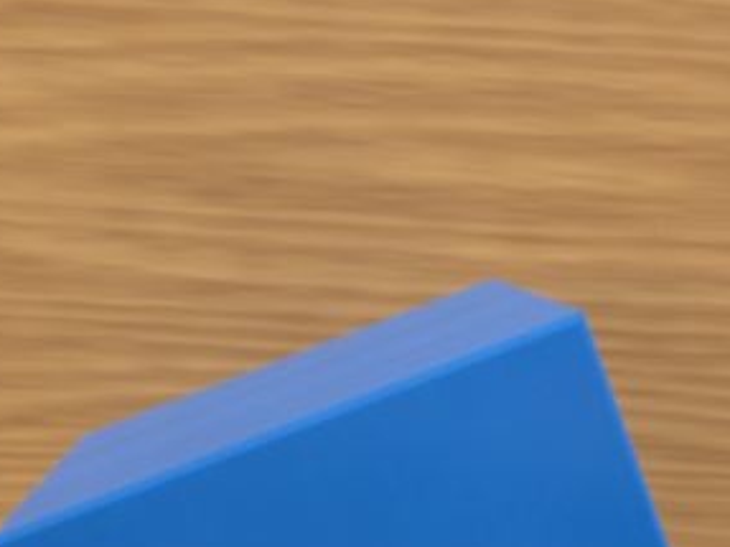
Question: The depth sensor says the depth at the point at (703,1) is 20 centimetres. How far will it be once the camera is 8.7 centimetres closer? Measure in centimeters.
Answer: 11.3 centimetres

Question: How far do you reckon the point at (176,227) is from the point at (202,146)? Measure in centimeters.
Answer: approximately 1.3 centimetres

